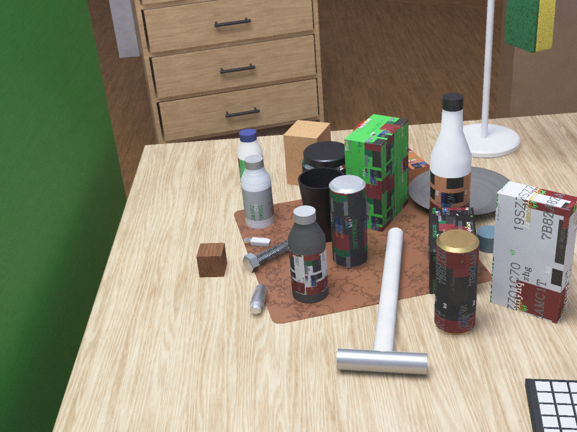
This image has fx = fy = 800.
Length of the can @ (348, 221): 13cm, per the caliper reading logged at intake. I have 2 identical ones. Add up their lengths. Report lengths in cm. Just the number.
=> 26
